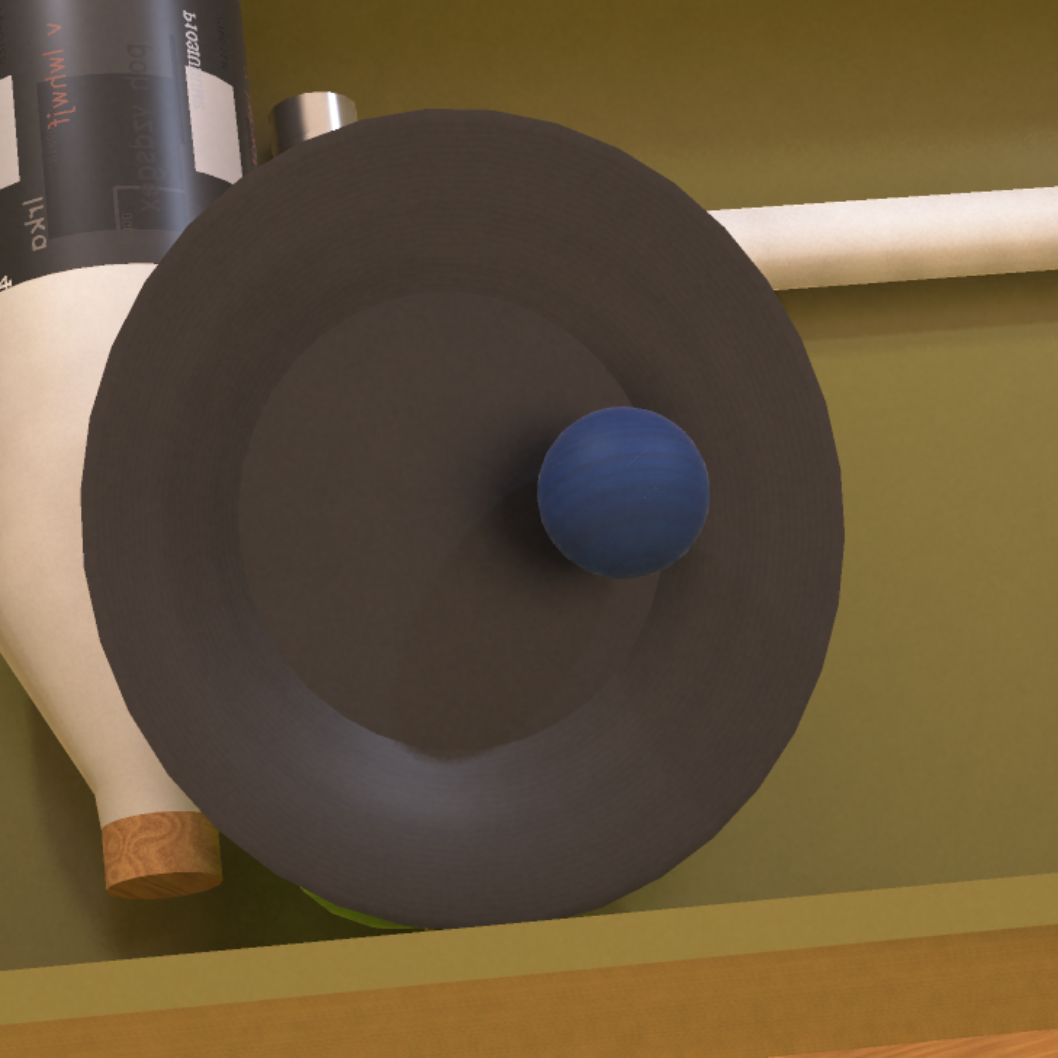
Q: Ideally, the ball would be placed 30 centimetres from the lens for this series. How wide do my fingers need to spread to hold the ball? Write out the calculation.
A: Depth: about 67.0 cm
Edge pixels: (537, 492), (708, 492)
Size in pixels = 708 - 537 = 171 px
Focal length: about 2740 px
Physical size = depth * size in pixels / focal length = 67.0 * 171 / 2740 = 4.2 cm
